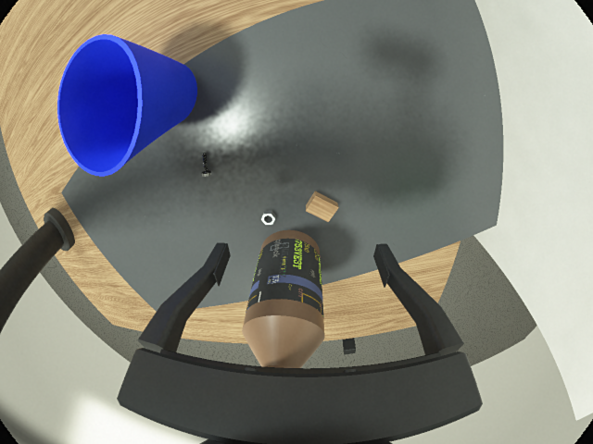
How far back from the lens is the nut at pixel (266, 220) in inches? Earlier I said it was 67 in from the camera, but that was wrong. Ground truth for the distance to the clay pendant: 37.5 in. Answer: about 9 in
